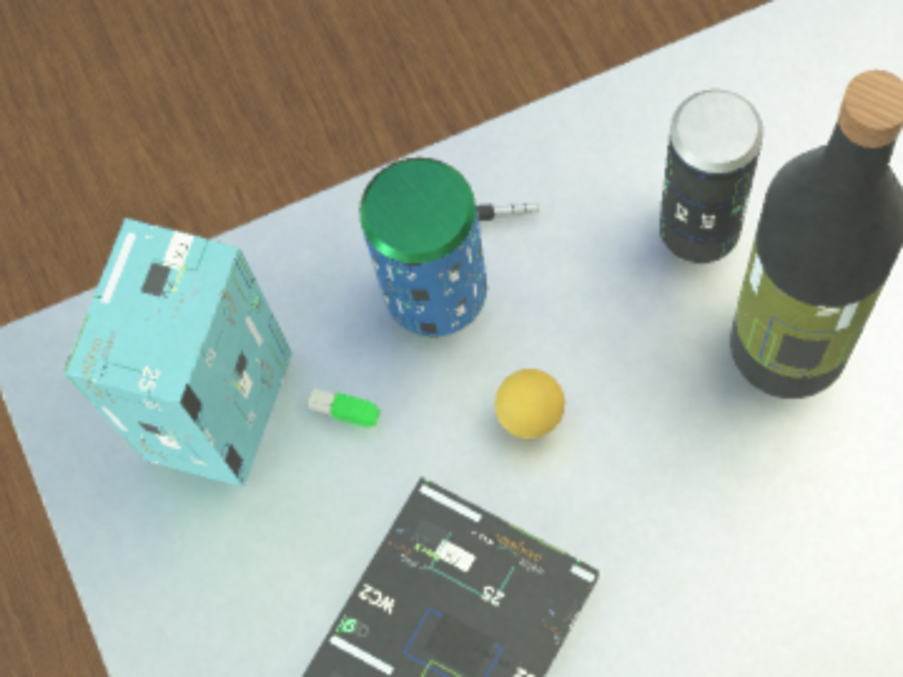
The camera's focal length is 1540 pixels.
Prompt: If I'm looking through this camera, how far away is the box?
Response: 0.798 m.

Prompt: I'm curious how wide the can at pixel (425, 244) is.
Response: 0.062 m.

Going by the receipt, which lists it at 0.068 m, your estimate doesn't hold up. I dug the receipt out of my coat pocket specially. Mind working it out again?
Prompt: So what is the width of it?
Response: 0.068 m.

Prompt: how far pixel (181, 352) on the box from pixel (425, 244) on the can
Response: 0.163 m.

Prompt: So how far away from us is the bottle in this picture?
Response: 0.843 m.

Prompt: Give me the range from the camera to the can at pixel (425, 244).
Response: 0.943 m.

